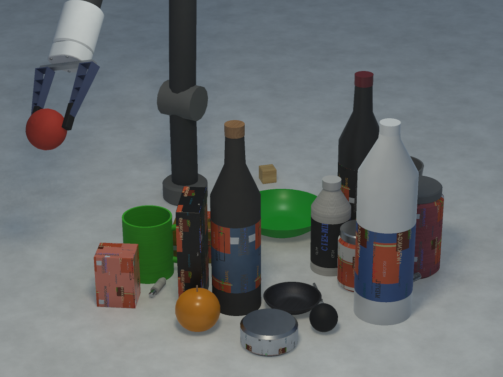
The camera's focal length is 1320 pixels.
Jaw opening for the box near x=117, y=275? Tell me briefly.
Maybe 0.07 metres.
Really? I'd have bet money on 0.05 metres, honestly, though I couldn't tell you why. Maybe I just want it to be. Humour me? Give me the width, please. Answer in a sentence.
I'd put it at 0.07 metres.
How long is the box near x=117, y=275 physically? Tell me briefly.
About 0.1 metres, I think.
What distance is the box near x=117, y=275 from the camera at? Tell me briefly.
2.02 metres, roughly.
